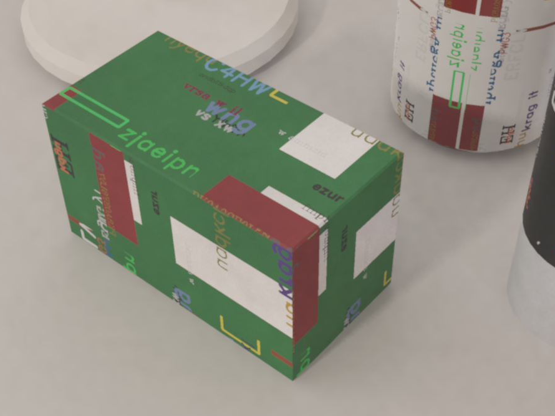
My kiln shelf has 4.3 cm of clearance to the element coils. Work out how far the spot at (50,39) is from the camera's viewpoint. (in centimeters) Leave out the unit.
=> 50.3
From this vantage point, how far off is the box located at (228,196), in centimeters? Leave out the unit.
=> 33.7
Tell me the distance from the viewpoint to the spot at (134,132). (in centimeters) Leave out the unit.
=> 36.3
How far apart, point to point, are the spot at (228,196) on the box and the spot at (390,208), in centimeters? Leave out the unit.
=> 6.7
